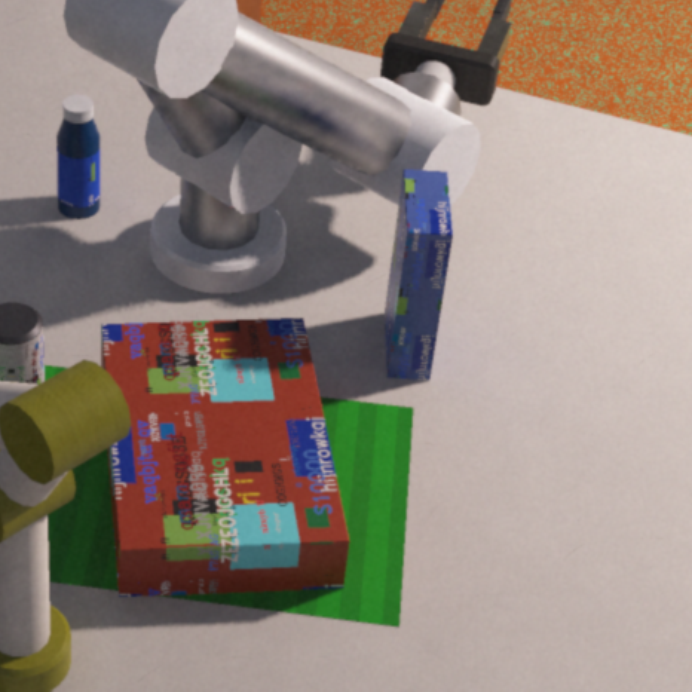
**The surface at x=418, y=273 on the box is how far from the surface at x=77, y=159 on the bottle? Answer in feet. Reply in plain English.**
The straight-line distance between the surface at x=77, y=159 on the bottle and the surface at x=418, y=273 on the box is 1.3 ft.

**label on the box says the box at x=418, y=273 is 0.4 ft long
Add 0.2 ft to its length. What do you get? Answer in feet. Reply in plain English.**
Going by the figure you gave, it's 0.6 ft.

